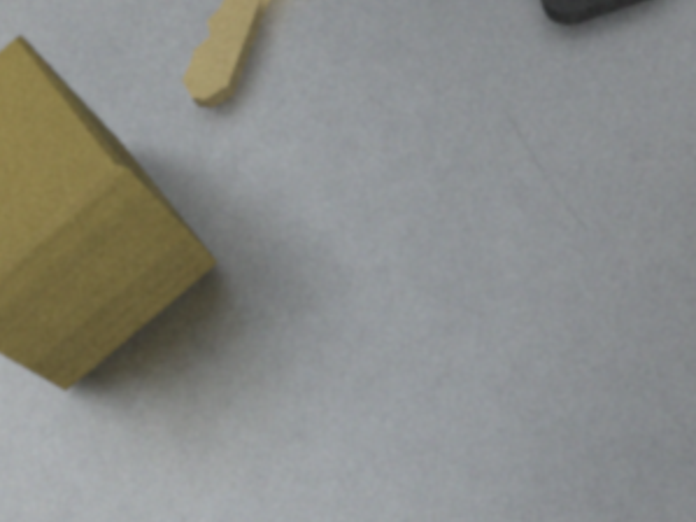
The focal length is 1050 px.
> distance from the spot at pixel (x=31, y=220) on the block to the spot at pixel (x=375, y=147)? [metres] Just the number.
0.054
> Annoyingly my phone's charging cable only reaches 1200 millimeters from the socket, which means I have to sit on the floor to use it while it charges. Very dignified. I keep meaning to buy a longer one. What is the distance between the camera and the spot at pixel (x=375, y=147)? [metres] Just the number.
0.163
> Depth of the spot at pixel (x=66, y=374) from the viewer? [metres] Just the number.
0.157
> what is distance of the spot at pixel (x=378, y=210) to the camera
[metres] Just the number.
0.158
